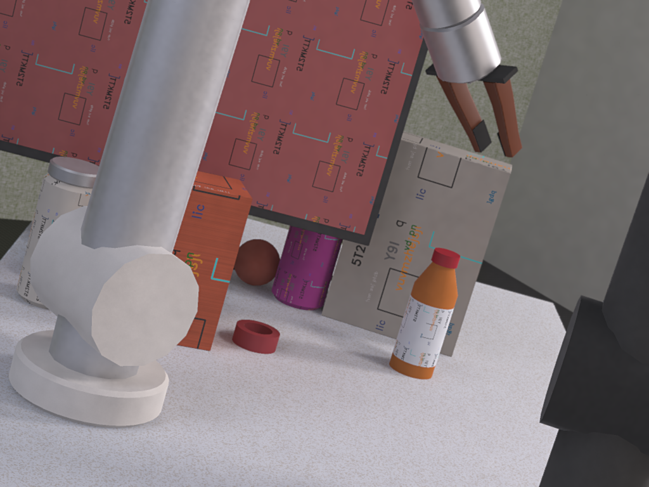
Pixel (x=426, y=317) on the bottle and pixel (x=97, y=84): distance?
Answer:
1.5 ft.
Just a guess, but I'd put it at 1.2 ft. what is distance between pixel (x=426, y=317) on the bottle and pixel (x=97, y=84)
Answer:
1.5 ft.
